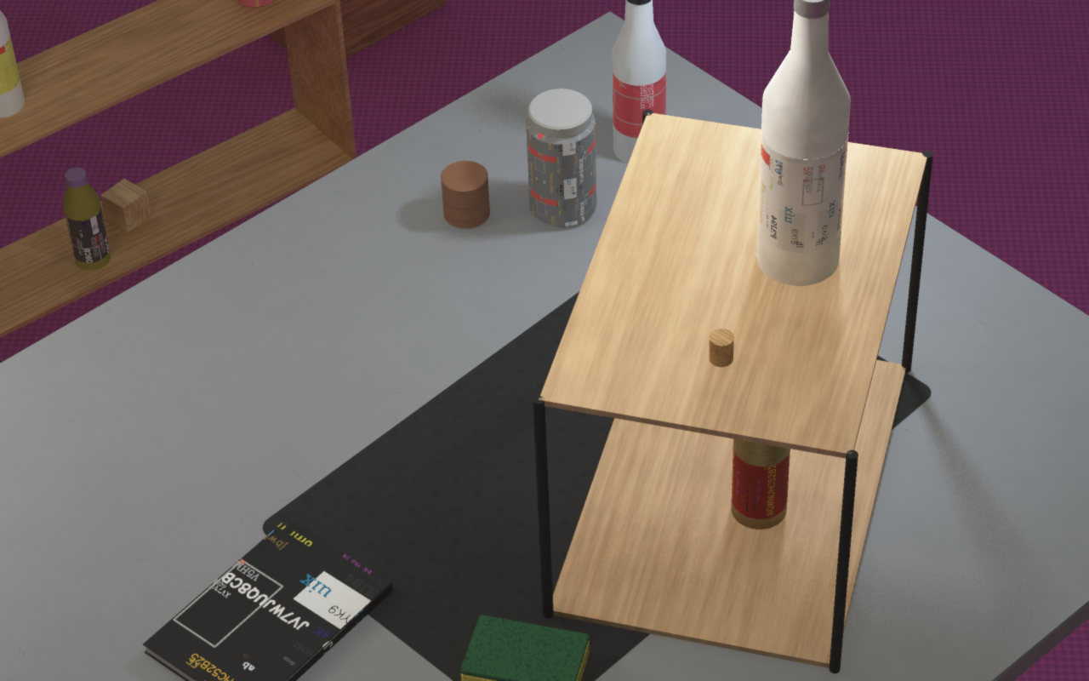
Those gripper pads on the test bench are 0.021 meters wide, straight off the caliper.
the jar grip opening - 0.07 meters
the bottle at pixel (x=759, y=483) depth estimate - 2.41 meters
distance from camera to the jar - 2.72 meters
